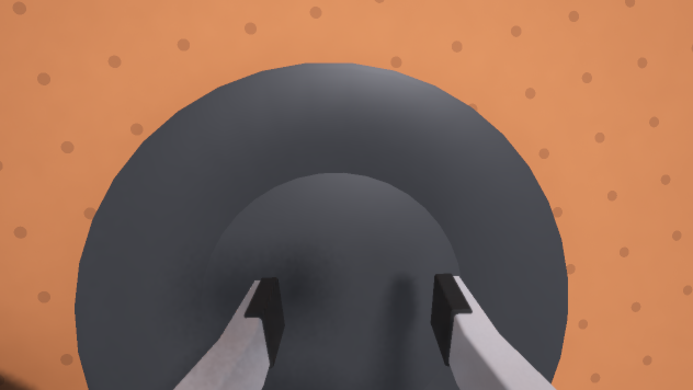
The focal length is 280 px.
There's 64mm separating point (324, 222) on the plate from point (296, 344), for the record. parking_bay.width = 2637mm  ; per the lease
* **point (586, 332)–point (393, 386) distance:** 114mm
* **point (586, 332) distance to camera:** 159mm
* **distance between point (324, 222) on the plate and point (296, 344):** 64mm
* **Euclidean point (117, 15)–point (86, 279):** 123mm
